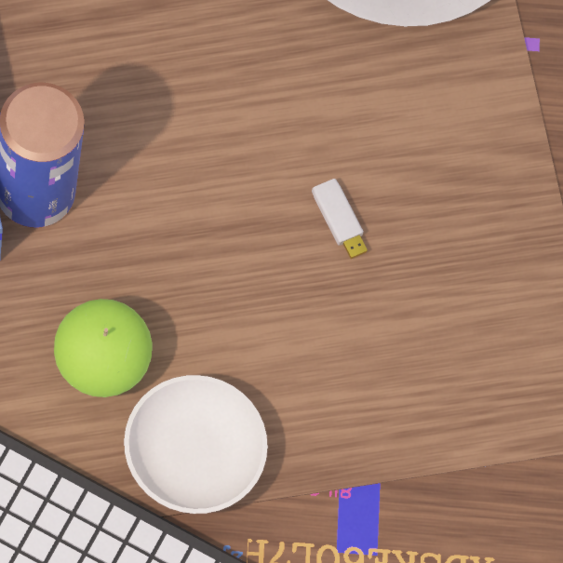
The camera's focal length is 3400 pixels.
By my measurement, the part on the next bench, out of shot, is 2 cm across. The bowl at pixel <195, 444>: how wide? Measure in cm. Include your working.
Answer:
Depth ≈ 217.9 cm
Opposite edges: (131, 412), (259, 476)
Apparent span = √((259 - 131)² + (476 - 412)²) = 143 px
Actual span = depth · apparent span / focal length = 217.9 · 143 / 3400 = 9.2 cm
